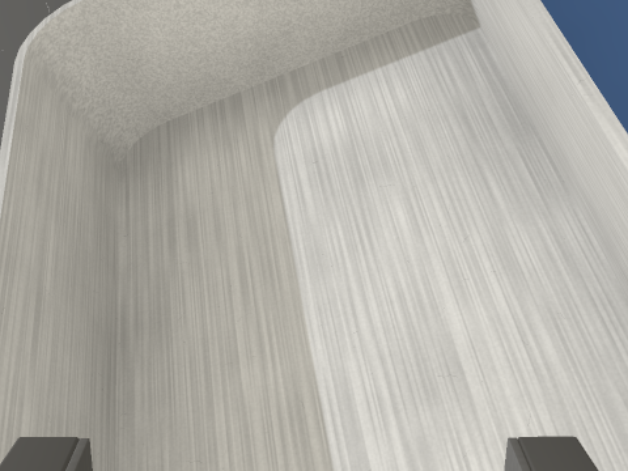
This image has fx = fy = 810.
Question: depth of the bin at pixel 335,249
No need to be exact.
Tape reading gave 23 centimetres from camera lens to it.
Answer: That's 23 centimetres.

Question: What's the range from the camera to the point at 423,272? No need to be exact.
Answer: Depth: 21 centimetres.

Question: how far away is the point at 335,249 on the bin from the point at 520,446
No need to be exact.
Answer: It comes to 15 centimetres.

